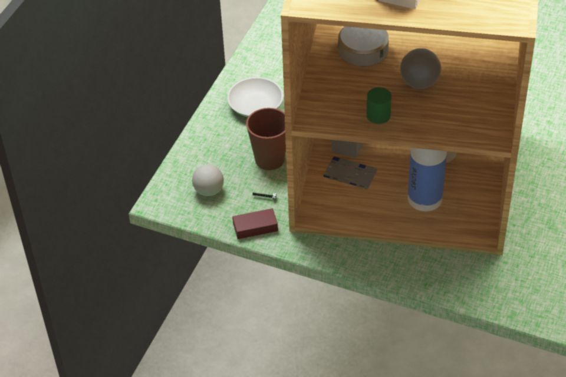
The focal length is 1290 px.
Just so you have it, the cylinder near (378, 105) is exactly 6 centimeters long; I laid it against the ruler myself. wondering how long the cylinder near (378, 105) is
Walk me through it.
Actual span = 6.0 cm, as given
There's nothing to calculate: the length is 6.0 cm.
